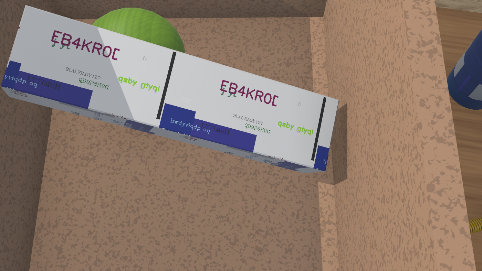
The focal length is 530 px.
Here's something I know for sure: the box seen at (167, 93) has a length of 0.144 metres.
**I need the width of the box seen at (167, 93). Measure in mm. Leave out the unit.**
39

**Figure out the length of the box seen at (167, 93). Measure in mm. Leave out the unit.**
144

